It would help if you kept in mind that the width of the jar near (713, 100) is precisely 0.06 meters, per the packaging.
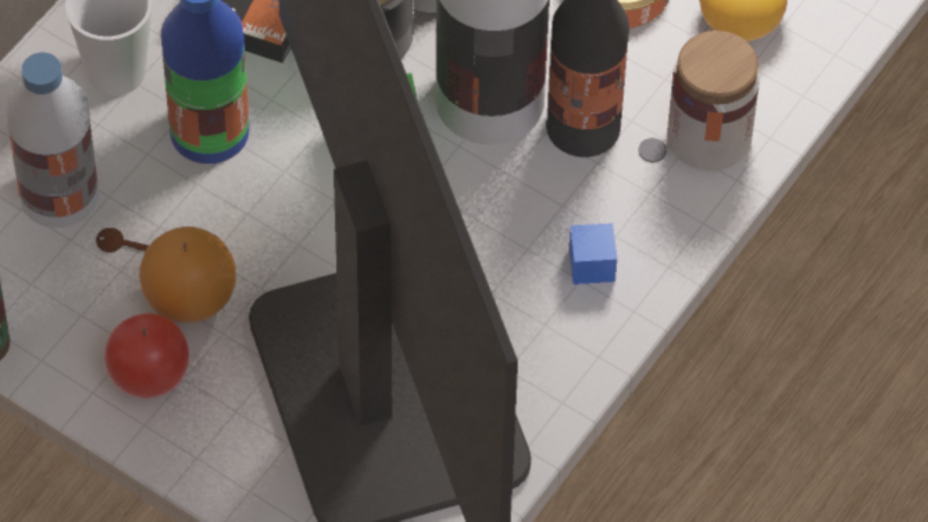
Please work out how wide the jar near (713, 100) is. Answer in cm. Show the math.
Actual size ≈ 6.0 cm (as stated)
There's nothing to calculate: the width is 6.0 cm.
